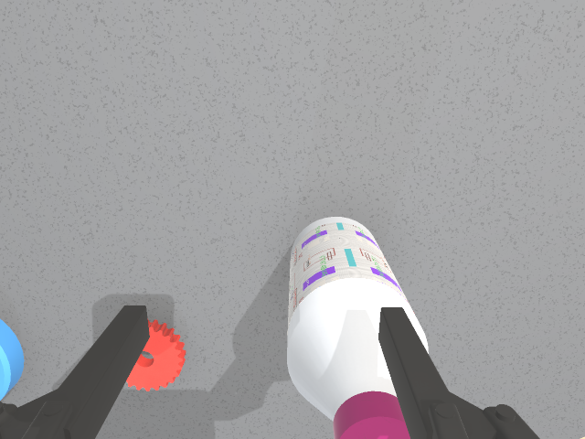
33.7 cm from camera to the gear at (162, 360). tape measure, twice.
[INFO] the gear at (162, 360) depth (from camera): 33.7 cm
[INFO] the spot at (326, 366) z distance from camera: 17.7 cm
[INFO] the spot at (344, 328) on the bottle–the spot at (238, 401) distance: 21.8 cm
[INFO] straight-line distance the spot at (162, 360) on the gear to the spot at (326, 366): 20.4 cm
